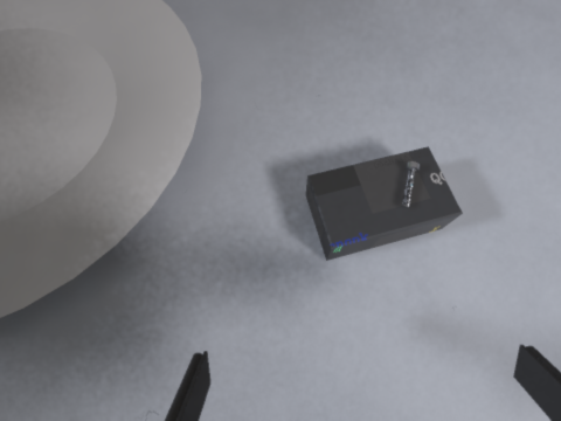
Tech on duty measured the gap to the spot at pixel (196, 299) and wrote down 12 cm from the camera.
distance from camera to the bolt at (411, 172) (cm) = 11
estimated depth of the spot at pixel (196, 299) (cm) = 12
